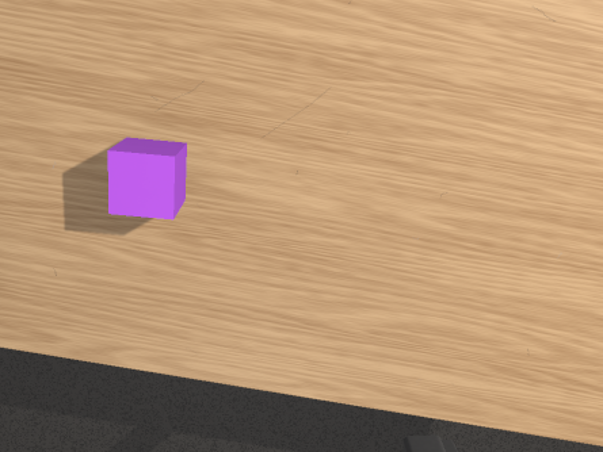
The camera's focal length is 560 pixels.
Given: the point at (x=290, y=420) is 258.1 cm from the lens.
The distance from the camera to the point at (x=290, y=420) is 258.1 cm.
